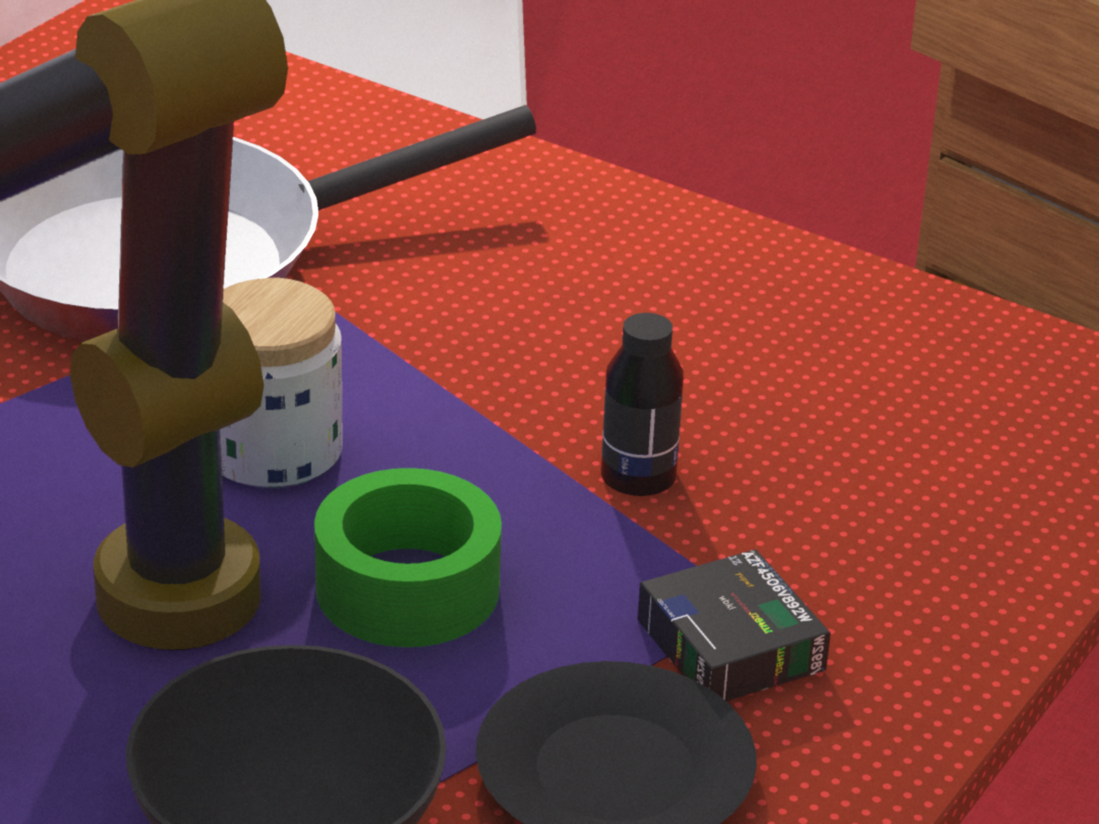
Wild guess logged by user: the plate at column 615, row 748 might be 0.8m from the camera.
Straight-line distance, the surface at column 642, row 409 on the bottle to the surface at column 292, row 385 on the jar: 0.2m.
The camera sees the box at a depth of 1.6m.
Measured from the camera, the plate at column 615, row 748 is 1.5m away.
